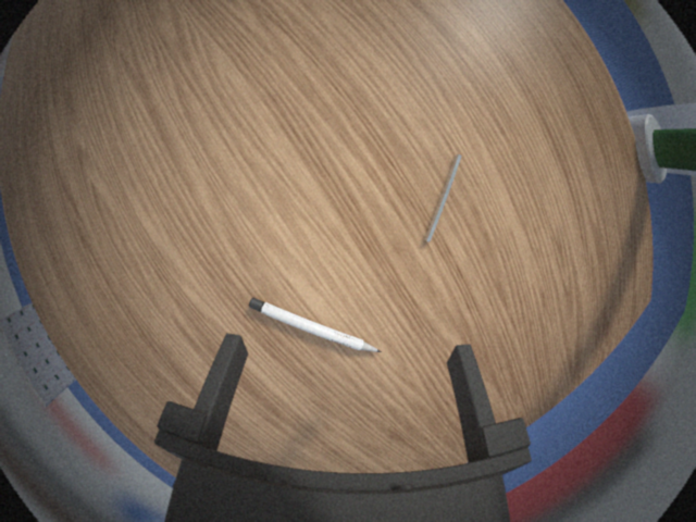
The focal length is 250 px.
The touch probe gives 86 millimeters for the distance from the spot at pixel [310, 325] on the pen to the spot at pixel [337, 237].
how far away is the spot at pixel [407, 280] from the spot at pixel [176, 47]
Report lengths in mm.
About 361 millimeters
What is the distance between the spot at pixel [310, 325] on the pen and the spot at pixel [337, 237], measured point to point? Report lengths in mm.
86 millimeters
